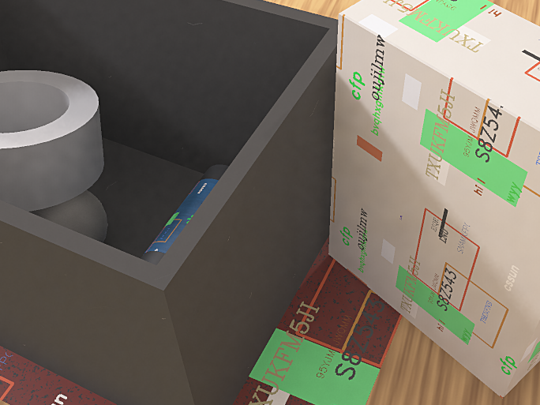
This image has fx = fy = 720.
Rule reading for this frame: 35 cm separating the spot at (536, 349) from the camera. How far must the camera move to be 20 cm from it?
15 cm.
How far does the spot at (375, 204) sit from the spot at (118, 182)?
18.8 cm.
